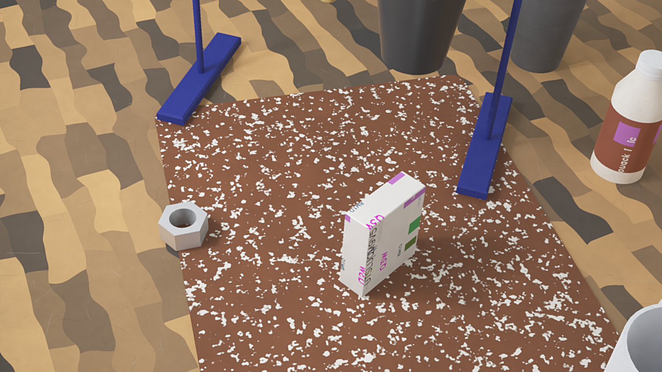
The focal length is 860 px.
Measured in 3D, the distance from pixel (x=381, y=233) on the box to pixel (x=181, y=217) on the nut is 197 mm.
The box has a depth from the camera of 700 mm.
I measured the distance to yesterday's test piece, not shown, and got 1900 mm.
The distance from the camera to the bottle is 811 mm.
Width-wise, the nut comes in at 43 mm.
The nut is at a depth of 785 mm.
